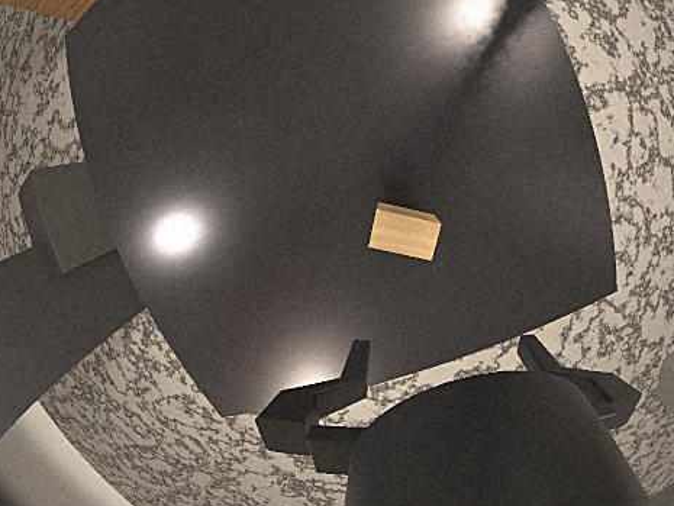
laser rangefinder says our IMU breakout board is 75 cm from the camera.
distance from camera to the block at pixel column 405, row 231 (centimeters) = 32
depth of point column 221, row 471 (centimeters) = 176
